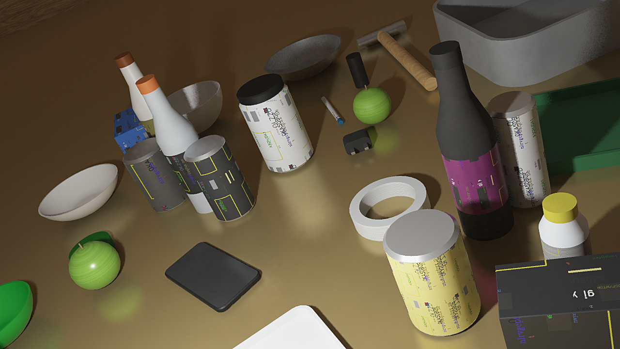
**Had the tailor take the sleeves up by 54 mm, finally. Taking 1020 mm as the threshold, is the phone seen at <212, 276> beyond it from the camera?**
No

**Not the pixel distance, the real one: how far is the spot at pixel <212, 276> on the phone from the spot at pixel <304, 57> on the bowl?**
692 mm

